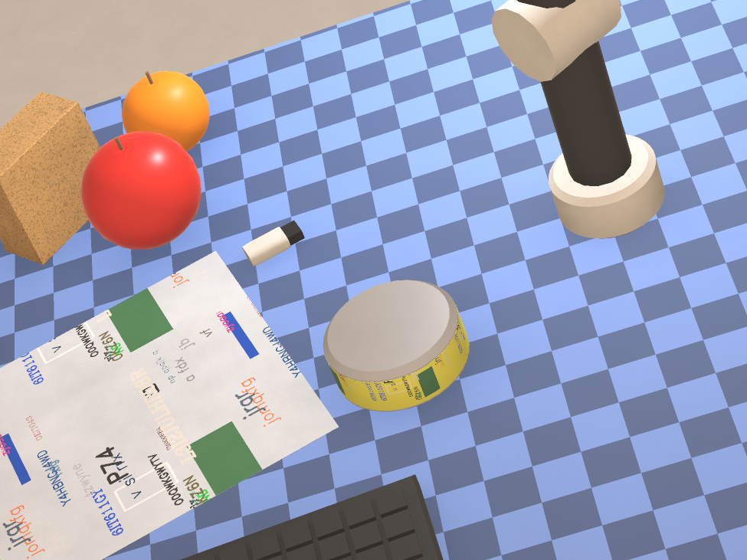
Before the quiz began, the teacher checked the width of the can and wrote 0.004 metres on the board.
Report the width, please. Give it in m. Roughly 0.08 metres. The 0.004 metres figure must have the wrong number or unit.
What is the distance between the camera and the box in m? 1.5 metres
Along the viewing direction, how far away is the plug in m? 1.45 metres
